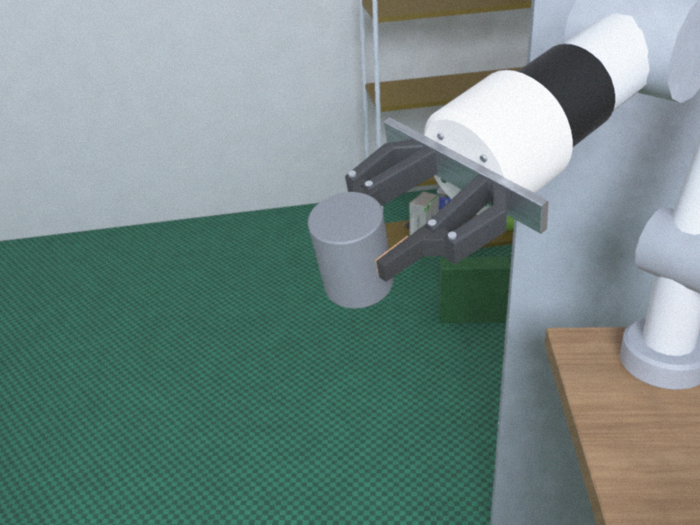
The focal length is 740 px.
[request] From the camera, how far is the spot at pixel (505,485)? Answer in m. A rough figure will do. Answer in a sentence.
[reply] That's 1.37 m.
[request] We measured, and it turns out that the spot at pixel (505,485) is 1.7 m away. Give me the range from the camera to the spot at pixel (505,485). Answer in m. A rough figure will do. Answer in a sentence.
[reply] That's given as 1.7 m.
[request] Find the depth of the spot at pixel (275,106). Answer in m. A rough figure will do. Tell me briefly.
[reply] Depth: 3.48 m.
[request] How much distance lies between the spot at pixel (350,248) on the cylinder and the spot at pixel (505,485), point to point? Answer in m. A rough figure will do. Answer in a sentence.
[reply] I get 1.37 m.
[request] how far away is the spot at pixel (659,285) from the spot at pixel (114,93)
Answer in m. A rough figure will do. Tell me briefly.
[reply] 2.88 m
